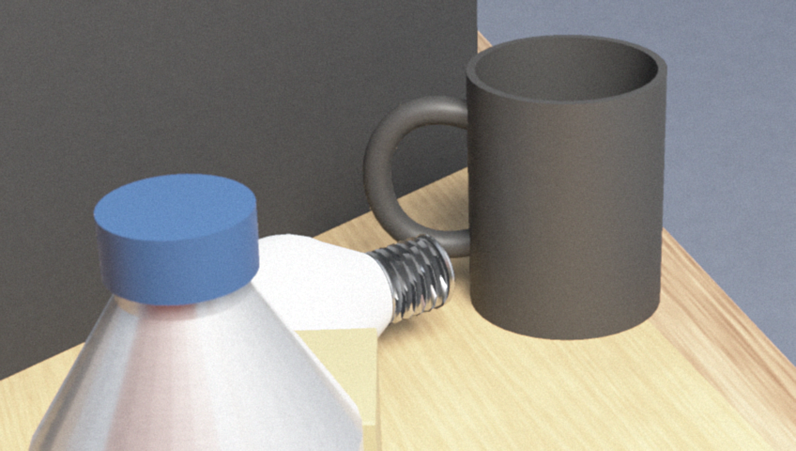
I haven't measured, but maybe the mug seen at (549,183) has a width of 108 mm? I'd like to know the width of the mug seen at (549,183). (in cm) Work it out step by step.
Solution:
Depth ≈ 63.4 cm
Endpoints: (363, 181), (663, 190)
Span in the image = √((663 - 363)² + (190 - 181)²) = 300 px
Focal length ≈ 1840 px
Physical span = depth · span in the image / focal length = 63.4 · 300 / 1840 = 10.3 cm
